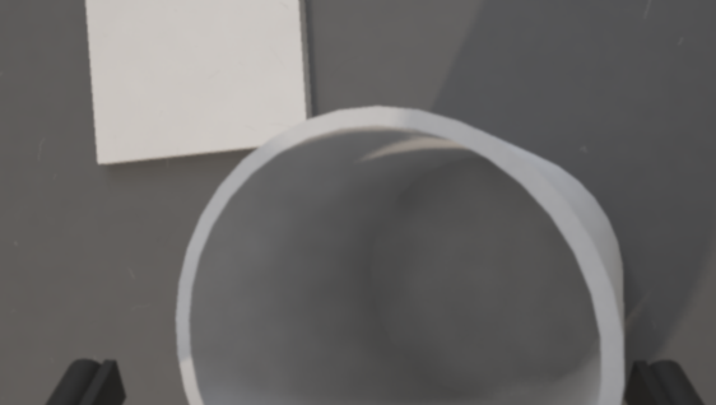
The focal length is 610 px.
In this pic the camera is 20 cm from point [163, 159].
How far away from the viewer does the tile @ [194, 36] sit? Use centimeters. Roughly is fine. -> 19
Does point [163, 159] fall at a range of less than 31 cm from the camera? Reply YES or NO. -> YES
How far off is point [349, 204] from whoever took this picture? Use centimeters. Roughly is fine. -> 14
